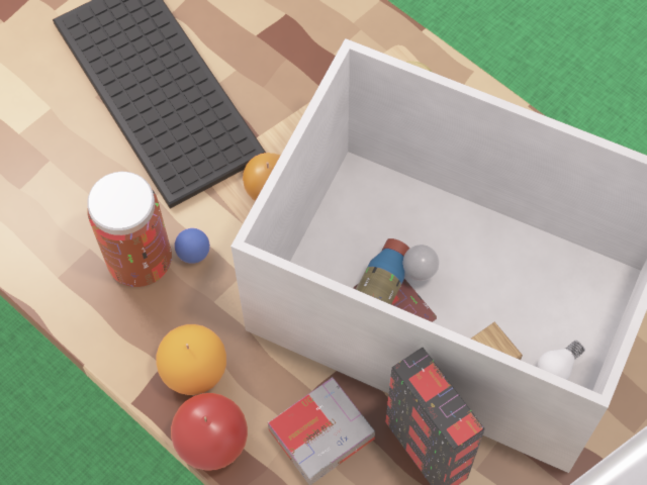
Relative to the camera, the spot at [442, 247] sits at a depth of 148.9 cm.
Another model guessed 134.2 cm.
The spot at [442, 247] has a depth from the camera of 148.9 cm.
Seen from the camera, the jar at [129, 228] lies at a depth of 134.5 cm.
